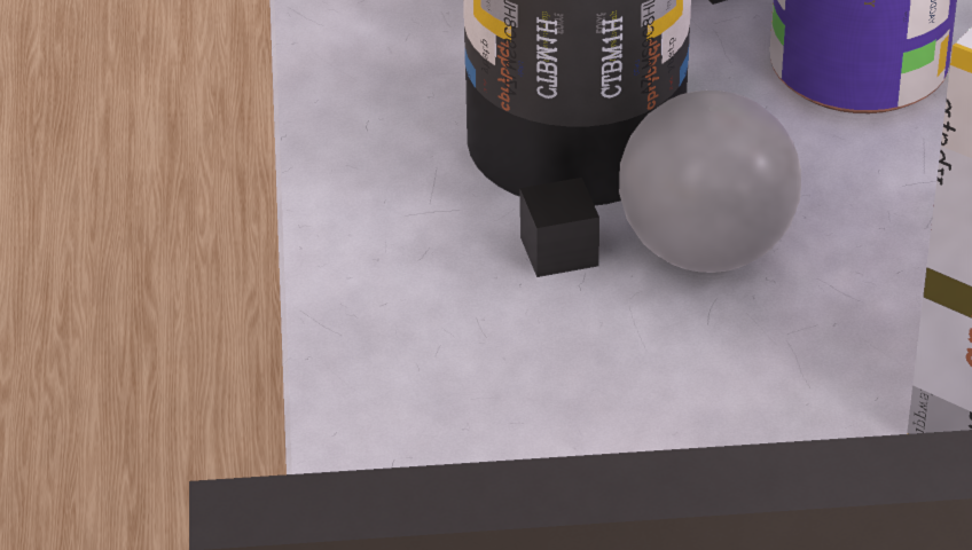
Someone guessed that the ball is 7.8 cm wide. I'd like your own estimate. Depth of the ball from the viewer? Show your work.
Actual size ≈ 6.7 cm
Endpoints: (619, 181), (800, 181)
Apparent size = 800 - 619 = 181 px
Focal length ≈ 2820 px
Distance from the camera = focal length * actual size / apparent size = 2820 * 6.7 / 181 = 104.4 cm
